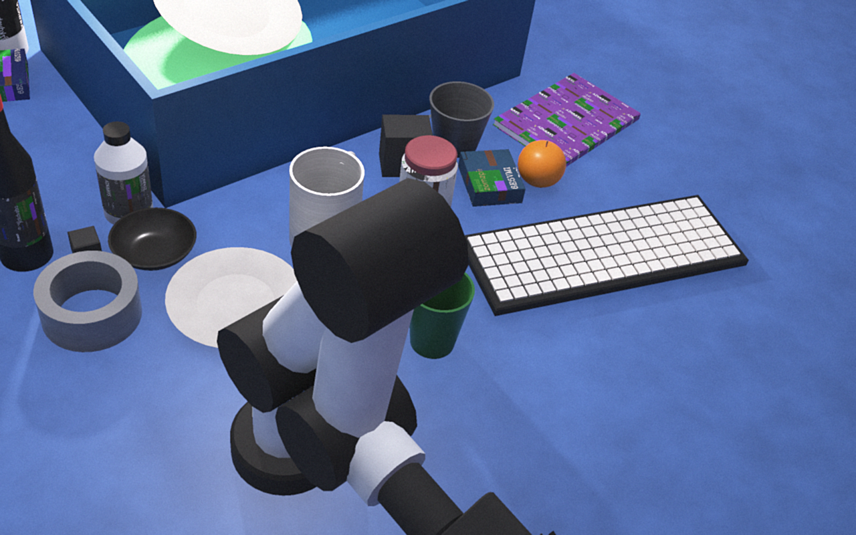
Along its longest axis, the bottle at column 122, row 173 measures 11 centimeters.
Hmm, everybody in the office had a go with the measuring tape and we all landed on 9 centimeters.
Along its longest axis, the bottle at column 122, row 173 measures 9 centimeters.
